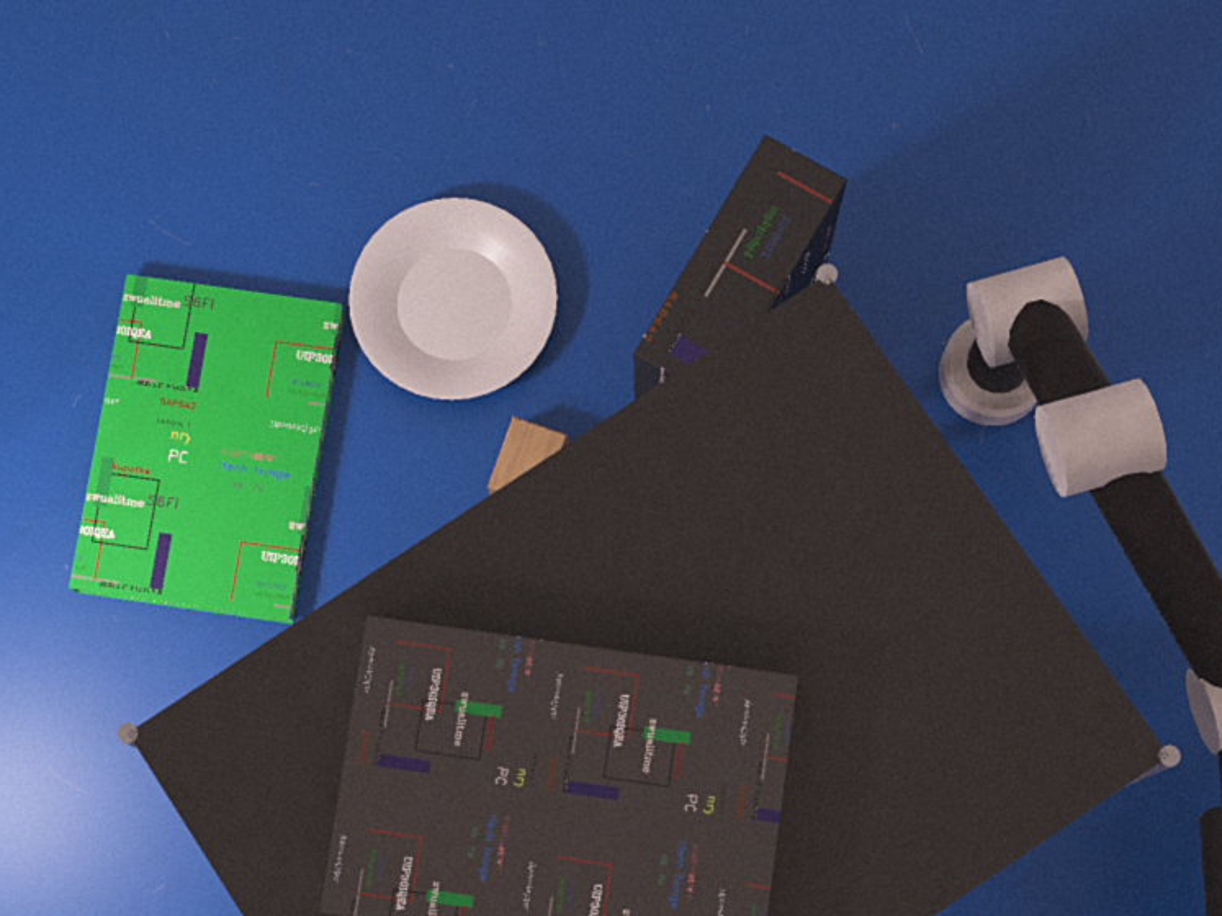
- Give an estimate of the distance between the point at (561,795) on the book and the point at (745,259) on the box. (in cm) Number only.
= 48.9
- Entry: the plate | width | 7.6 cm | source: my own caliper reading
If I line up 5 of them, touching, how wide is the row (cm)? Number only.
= 38
